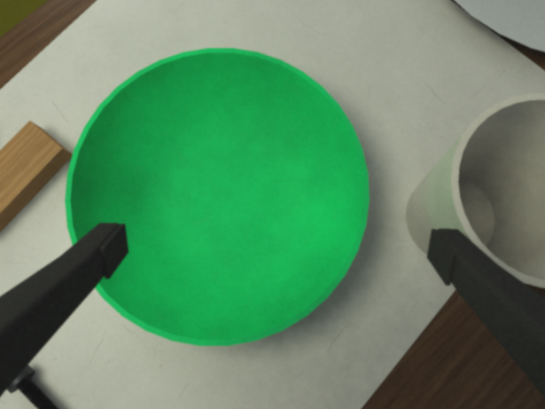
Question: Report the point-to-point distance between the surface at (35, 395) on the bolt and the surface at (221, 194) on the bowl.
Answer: 6.1 inches.

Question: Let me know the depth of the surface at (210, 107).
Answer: 10.1 inches.

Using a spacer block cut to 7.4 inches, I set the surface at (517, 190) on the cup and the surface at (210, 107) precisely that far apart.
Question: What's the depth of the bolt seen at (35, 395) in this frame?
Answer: 9.2 inches.

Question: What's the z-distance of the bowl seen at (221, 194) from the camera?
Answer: 10.2 inches.

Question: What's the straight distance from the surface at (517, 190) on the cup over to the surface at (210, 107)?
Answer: 7.4 inches.

